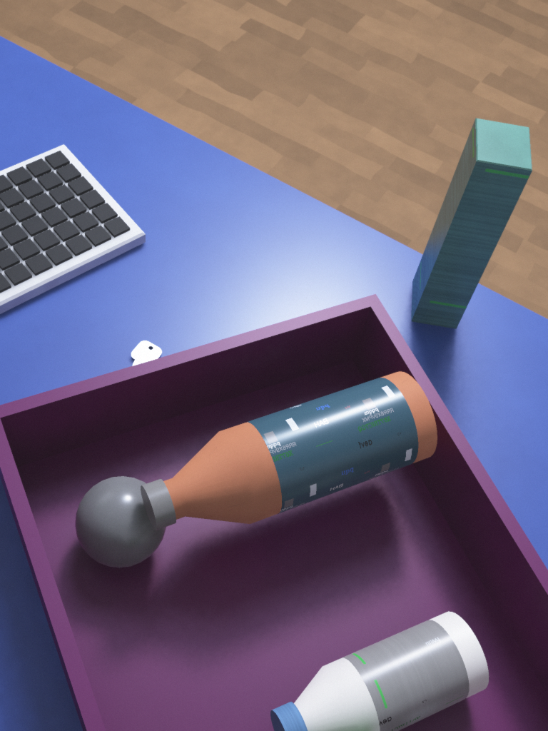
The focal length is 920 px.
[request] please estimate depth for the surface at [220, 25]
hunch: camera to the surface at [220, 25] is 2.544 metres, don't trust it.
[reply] 2.228 metres
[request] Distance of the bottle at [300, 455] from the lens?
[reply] 0.589 metres
